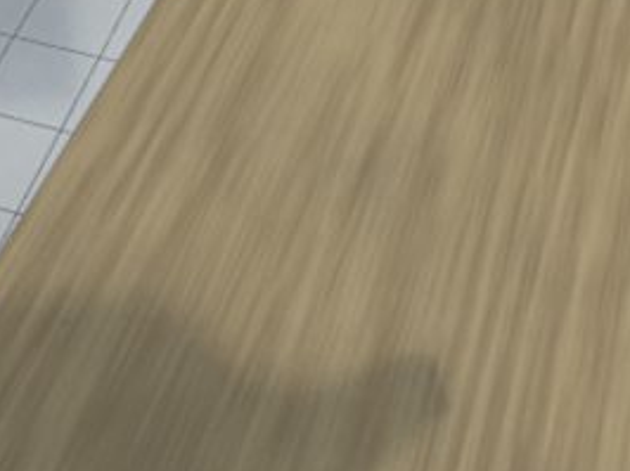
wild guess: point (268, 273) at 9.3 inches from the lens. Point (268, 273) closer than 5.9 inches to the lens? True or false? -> False
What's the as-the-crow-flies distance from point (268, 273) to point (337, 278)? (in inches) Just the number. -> 0.7
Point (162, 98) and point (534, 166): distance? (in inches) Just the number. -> 4
